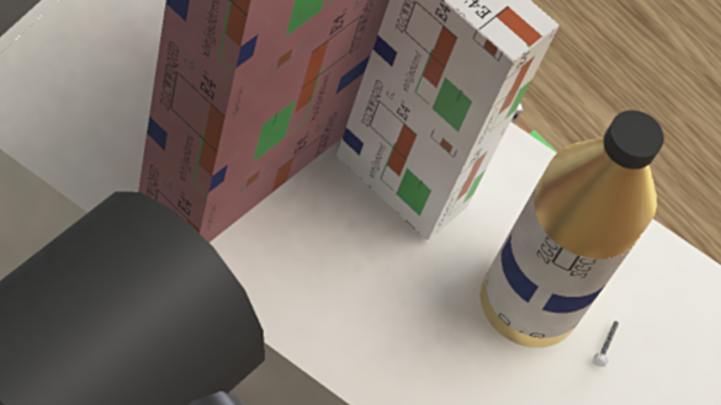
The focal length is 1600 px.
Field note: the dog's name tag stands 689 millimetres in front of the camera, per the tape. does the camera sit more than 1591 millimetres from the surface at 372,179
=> nope
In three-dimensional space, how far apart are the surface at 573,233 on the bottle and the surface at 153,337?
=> about 330 millimetres
